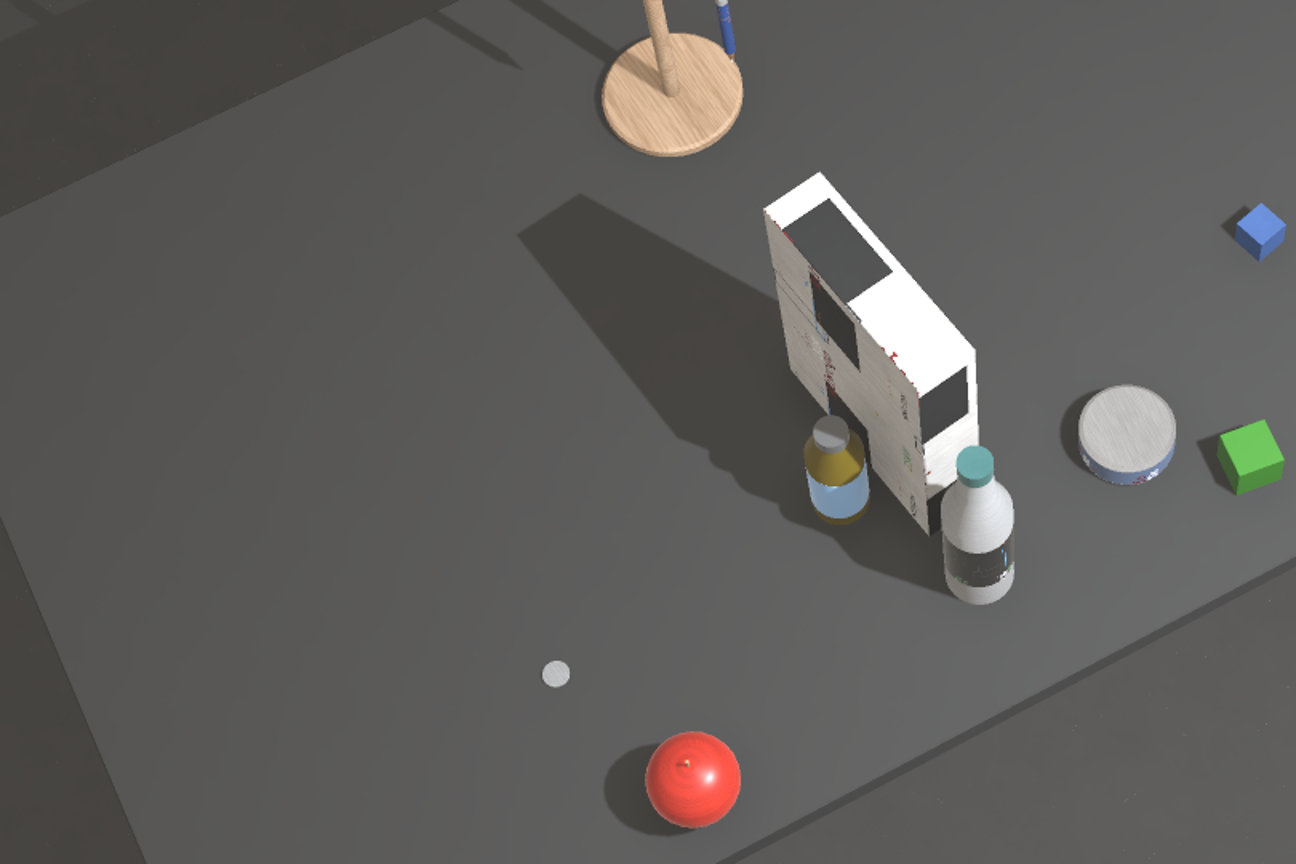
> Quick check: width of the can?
0.08 meters
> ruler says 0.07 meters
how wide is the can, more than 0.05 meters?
yes
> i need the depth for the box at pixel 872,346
1.86 meters
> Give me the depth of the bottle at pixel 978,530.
1.91 meters
